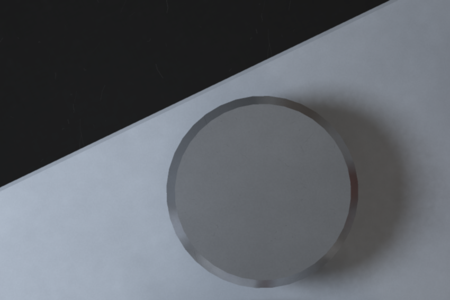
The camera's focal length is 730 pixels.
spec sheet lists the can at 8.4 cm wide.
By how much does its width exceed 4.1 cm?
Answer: 4.3 cm
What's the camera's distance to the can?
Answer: about 31.7 cm
